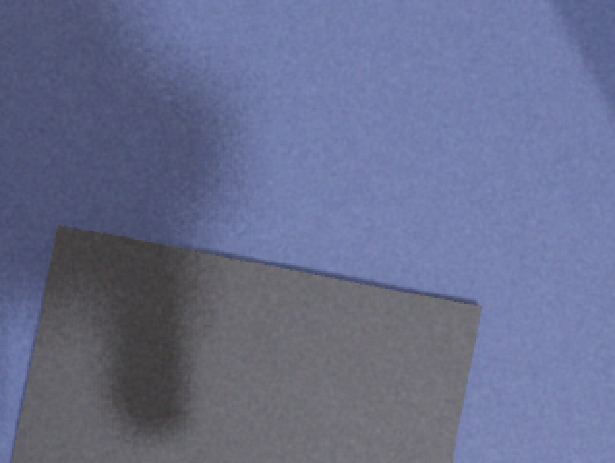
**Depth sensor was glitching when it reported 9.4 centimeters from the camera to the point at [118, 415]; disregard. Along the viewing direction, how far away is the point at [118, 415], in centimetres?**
20.6

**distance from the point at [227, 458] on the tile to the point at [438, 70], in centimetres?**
8

